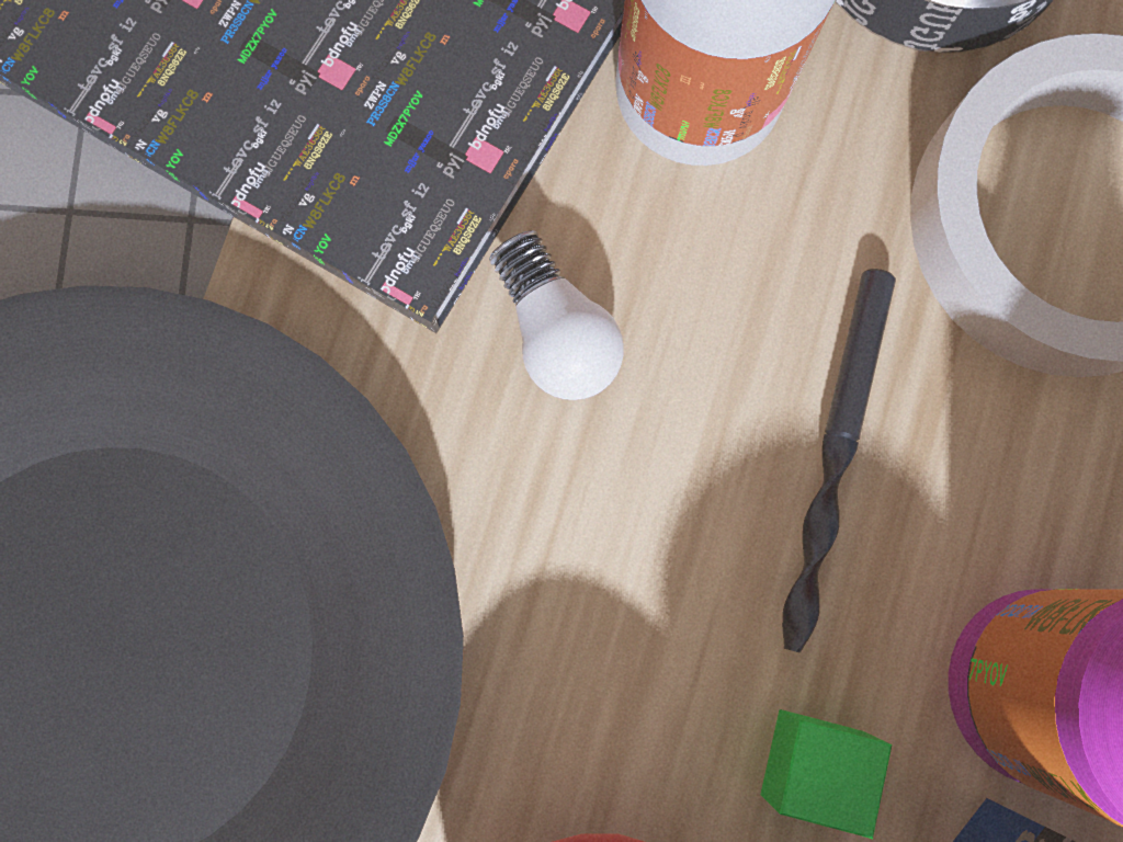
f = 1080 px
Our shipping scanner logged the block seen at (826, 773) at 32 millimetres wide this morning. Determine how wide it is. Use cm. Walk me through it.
Actual span ≈ 3.2 cm (given)
No estimate is needed, so the answer is 3.2 cm.
